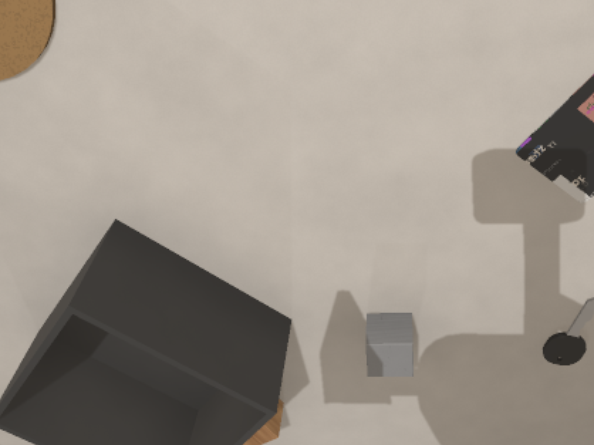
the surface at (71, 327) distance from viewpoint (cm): 49
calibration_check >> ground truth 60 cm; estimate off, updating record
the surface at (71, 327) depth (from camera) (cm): 60
